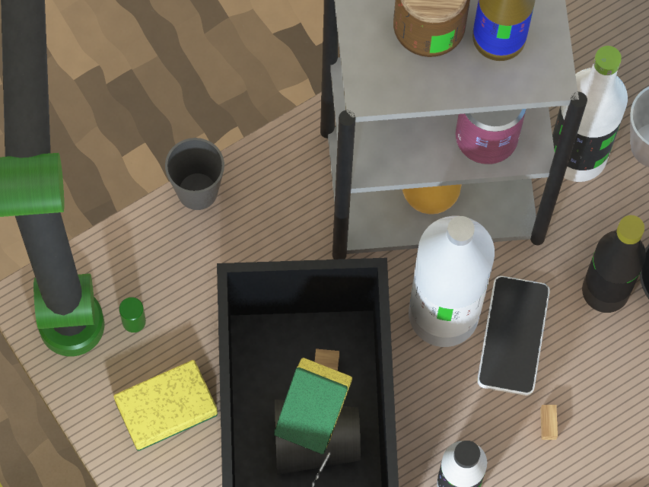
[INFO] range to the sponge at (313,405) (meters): 2.66
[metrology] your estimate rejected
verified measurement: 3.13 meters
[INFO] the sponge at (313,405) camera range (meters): 3.13
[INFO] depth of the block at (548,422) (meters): 3.29
